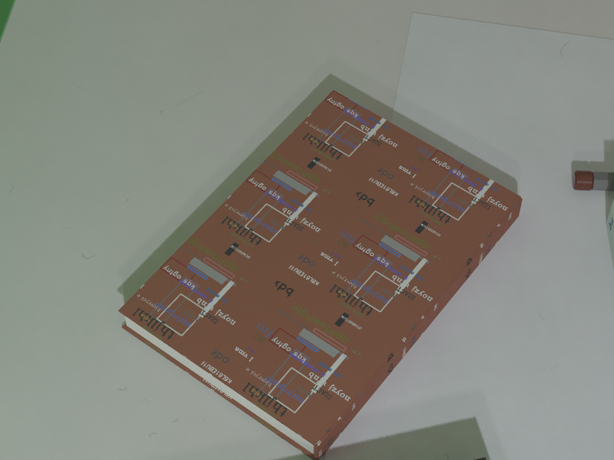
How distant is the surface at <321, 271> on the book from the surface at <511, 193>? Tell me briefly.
11 cm
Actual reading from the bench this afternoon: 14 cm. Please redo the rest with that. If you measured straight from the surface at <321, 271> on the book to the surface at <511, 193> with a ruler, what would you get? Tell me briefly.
14 cm
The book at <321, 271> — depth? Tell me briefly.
That's 86.8 cm.
